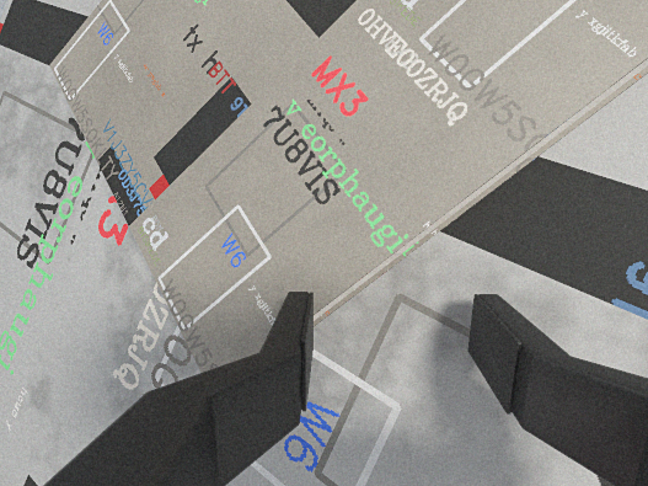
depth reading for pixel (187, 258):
125 mm.
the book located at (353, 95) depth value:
106 mm.
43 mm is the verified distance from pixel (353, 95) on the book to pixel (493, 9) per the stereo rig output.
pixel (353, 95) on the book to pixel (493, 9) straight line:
43 mm.
